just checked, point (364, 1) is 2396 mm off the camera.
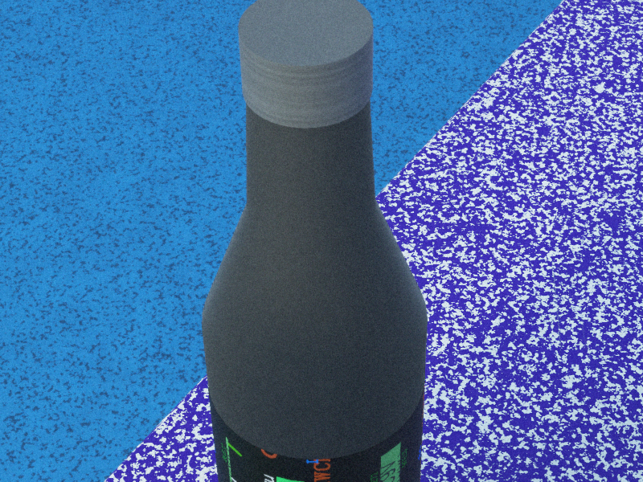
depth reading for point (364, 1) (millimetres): 2396
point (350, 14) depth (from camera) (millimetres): 323
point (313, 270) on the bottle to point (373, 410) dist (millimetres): 46
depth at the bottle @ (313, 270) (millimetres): 348
